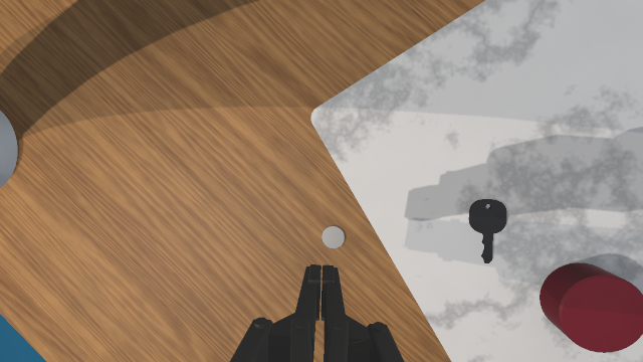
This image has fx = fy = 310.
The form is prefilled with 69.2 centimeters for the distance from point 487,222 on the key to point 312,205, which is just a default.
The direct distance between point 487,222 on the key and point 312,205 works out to 13.5 centimeters.
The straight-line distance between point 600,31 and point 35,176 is 48.2 centimeters.
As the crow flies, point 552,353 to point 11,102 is 51.4 centimeters.
